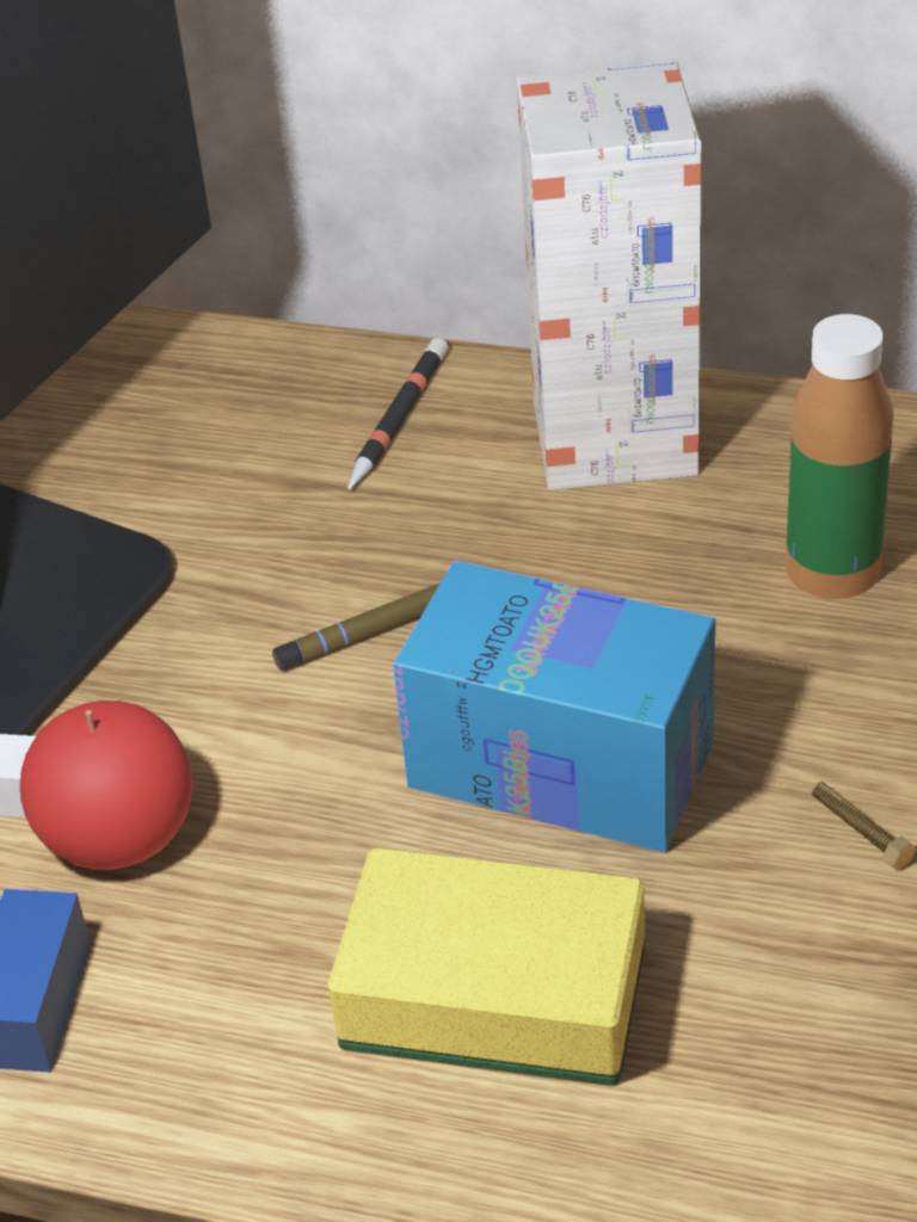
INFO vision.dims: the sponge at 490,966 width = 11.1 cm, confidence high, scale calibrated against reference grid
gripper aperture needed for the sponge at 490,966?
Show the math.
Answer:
True span ≈ 11.1 cm (your figure)
There's nothing to calculate: the width is 11.1 cm.
